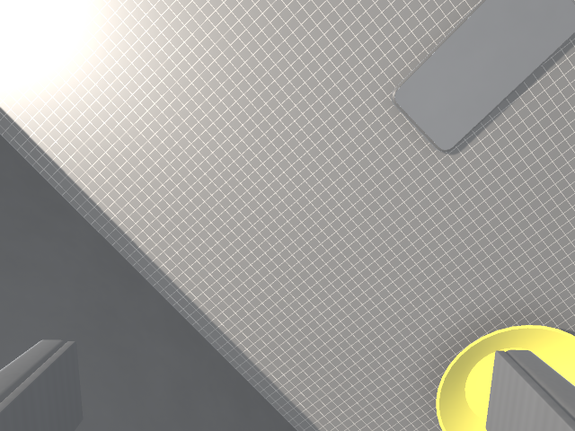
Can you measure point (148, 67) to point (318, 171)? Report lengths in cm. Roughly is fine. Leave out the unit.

18

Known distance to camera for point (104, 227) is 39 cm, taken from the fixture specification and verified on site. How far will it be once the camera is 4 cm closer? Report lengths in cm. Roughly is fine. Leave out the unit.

35

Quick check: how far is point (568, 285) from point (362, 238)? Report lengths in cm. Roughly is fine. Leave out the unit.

20

